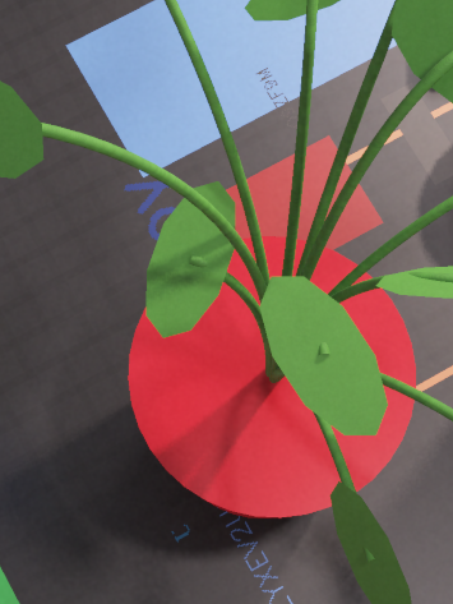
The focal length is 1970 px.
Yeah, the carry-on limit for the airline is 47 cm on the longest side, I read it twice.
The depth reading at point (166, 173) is 61.3 cm.
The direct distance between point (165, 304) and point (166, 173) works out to 12.4 cm.
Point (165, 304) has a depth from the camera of 73 cm.
